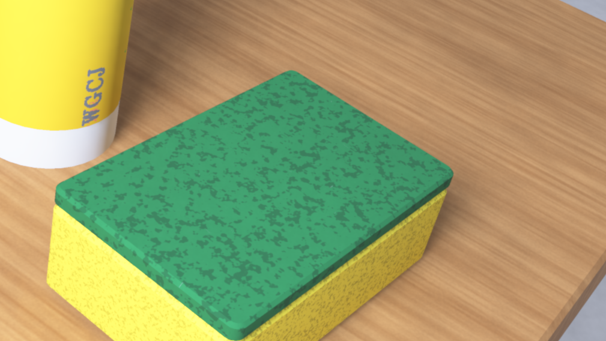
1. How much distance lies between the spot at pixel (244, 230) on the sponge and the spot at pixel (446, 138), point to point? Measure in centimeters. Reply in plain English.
Looks like 14.2 cm.
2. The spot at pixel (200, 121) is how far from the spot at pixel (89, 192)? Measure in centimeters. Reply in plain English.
About 4.8 cm, straight-line.
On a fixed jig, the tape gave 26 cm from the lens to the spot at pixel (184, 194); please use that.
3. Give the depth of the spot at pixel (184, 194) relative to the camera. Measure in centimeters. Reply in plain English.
The depth is 26 cm.
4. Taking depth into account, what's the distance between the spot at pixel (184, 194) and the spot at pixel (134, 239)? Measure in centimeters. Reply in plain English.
I get 2.2 cm.
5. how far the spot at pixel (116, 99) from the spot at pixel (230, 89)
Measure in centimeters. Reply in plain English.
I get 5.9 cm.
